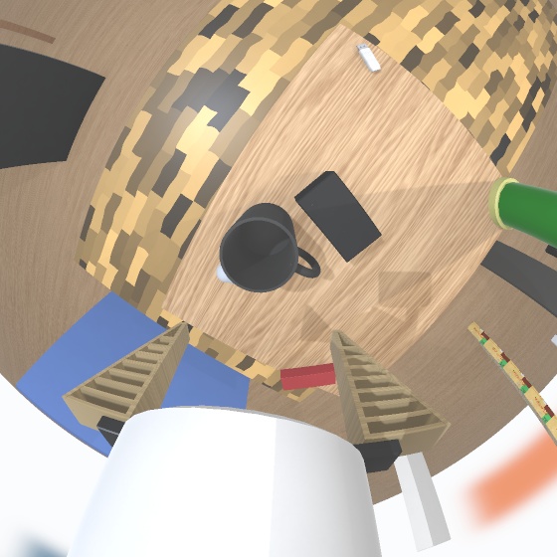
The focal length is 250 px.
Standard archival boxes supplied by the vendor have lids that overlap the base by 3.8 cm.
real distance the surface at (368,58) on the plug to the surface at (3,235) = 271 cm
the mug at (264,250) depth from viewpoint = 34.7 cm
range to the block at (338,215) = 27 cm
